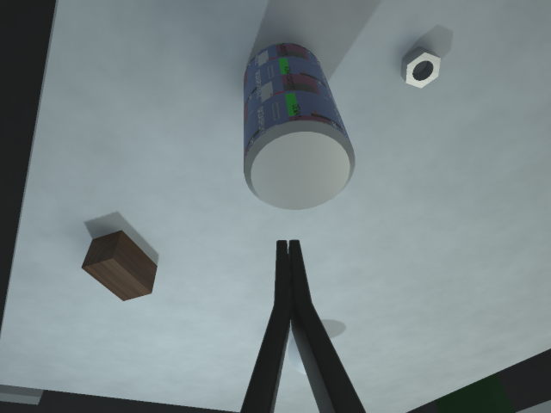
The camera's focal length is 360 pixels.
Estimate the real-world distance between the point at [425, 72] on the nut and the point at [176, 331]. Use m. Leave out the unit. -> 0.501
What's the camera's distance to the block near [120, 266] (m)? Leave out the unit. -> 0.387
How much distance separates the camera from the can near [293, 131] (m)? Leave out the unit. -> 0.191
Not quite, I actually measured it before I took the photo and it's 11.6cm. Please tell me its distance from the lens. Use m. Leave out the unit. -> 0.116
